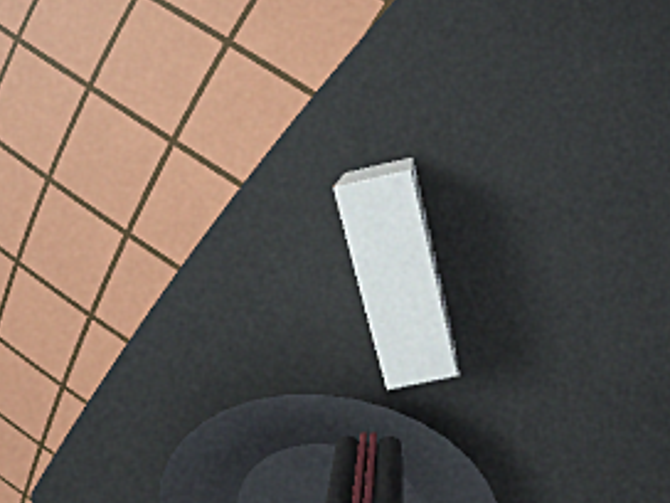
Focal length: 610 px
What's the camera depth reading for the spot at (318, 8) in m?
0.239 metres.
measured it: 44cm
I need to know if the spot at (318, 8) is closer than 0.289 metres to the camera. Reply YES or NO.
NO
